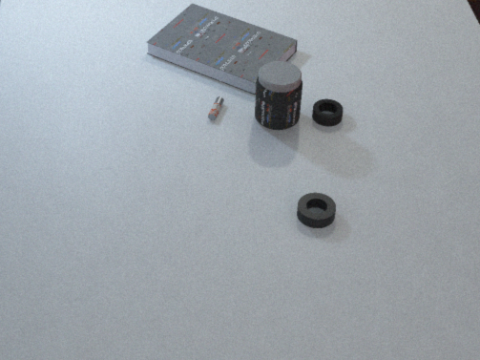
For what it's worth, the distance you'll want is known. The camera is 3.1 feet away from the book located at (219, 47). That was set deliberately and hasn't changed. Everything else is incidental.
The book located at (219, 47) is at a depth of 3.1 feet.
